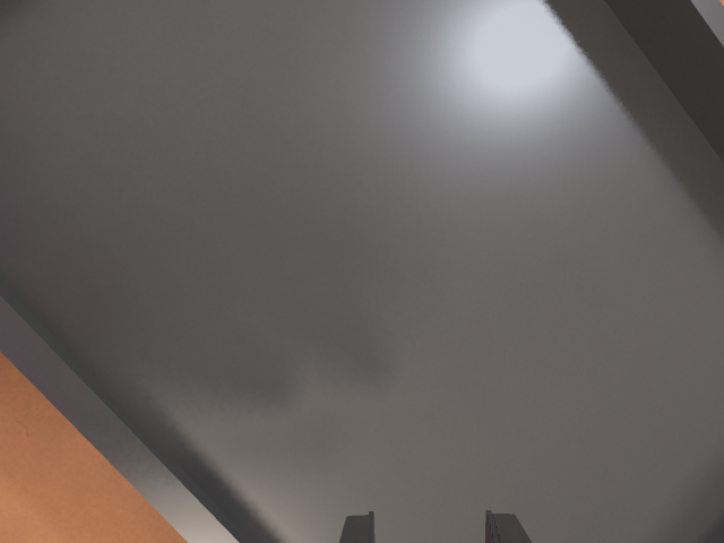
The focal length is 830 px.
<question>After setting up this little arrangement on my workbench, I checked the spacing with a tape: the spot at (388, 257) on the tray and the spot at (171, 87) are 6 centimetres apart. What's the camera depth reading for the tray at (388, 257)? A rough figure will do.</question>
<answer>19 centimetres</answer>
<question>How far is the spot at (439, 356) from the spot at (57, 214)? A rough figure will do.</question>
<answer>9 centimetres</answer>
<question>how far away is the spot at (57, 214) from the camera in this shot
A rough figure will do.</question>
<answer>17 centimetres</answer>
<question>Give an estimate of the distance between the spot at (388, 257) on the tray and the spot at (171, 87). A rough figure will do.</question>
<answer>6 centimetres</answer>
